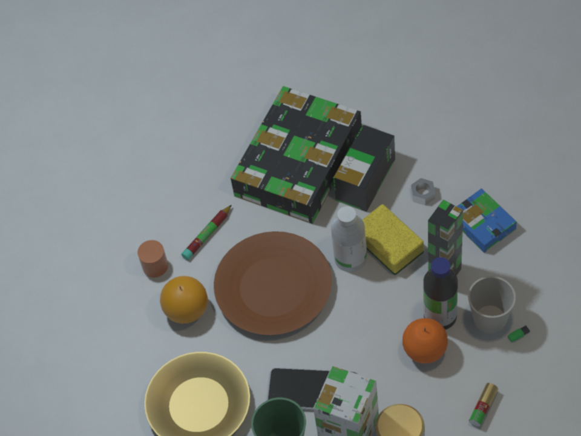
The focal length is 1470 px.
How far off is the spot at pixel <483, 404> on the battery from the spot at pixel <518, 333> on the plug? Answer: 0.14 m
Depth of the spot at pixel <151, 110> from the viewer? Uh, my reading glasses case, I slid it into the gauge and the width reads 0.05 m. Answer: 2.69 m
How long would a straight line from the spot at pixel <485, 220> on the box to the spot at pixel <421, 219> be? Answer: 0.11 m
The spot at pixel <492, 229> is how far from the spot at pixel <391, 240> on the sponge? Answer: 0.17 m
